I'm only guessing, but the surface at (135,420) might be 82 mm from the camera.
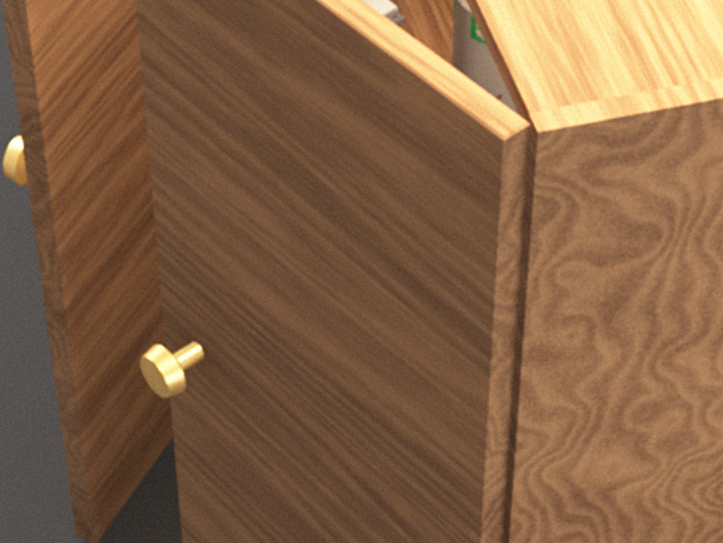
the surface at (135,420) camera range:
1515 mm
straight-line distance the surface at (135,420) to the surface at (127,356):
61 mm
